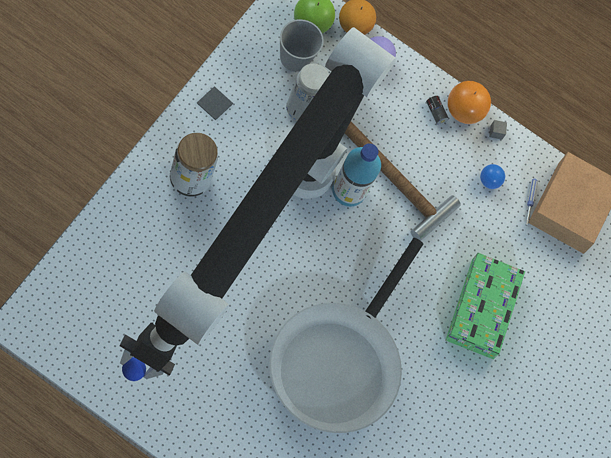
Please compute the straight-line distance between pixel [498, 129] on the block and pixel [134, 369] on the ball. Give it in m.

0.9 metres.

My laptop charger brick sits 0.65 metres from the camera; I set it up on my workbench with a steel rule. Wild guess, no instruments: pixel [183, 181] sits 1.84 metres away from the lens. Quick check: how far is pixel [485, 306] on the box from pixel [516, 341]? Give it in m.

0.1 metres.

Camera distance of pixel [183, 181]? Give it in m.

2.8 metres.

